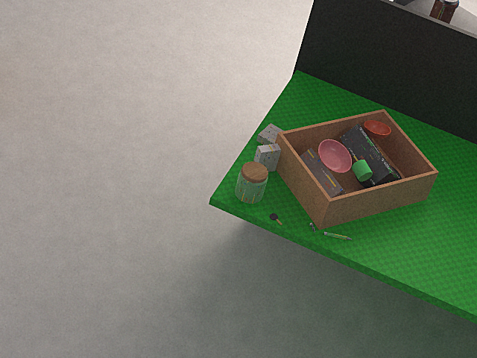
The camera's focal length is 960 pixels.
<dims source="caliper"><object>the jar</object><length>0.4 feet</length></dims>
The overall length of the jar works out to 0.4 feet.
